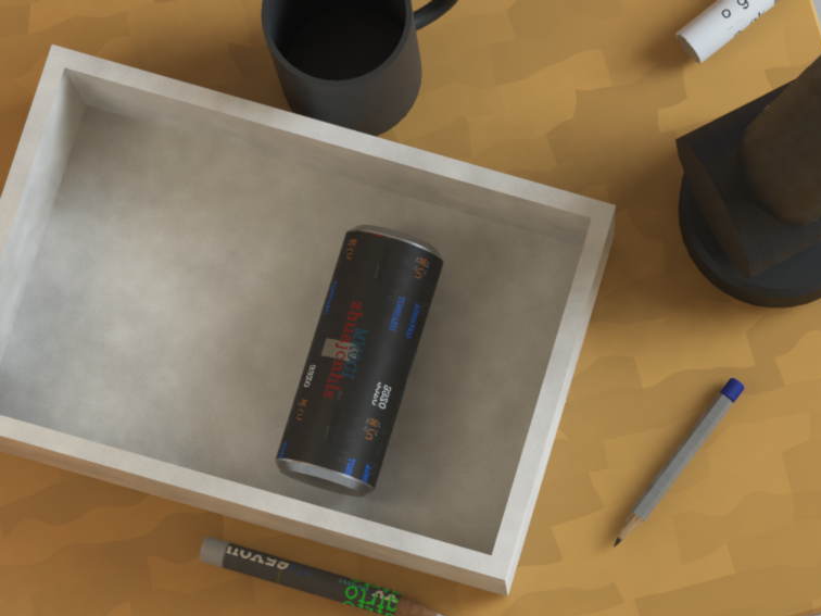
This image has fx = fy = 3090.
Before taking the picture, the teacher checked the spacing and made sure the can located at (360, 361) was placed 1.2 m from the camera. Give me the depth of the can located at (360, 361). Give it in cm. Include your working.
Distance from the camera ≈ 120.0 cm (as stated)
So the depth is 120.0 cm.
